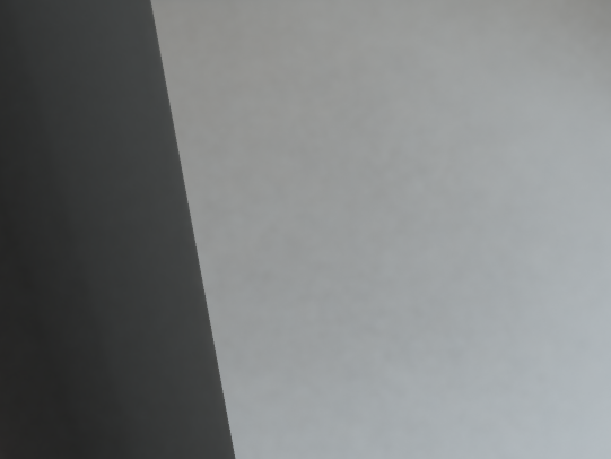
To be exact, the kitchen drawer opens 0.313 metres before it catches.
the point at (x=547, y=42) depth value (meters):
1.077
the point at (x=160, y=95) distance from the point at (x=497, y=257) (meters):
0.691
